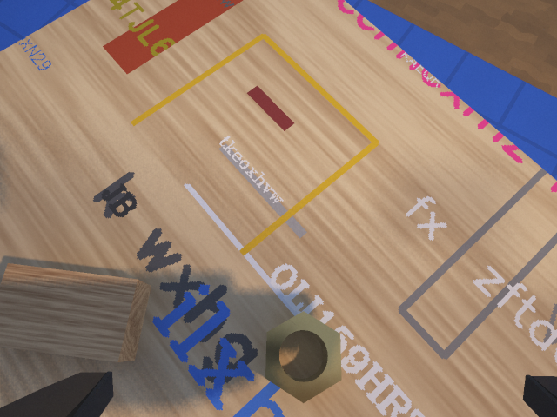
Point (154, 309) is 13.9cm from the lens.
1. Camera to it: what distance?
You said it's 13.9cm.
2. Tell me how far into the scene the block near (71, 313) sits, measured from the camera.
The camera is 12.4cm from the block near (71, 313).
